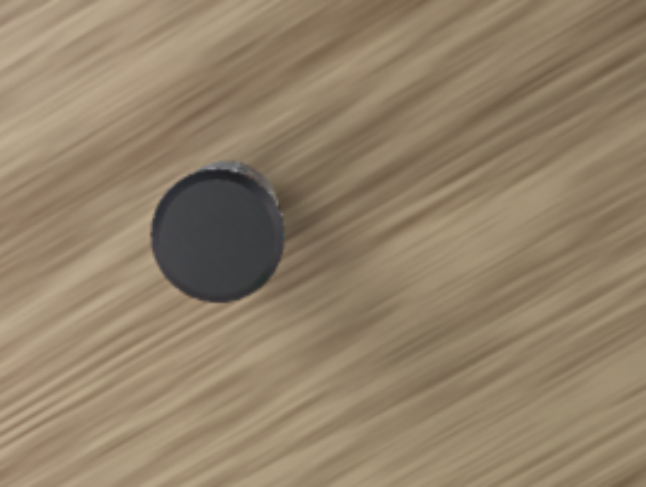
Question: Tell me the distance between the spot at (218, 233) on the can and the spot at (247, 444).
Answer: Roughly 18.5 cm.

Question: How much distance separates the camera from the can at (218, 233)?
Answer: Roughly 39.2 cm.

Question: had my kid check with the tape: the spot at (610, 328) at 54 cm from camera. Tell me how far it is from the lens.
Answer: 54 cm.

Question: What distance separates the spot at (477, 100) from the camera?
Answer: Roughly 52.3 cm.

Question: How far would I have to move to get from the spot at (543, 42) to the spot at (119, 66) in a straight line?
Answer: Roughly 21.4 cm.

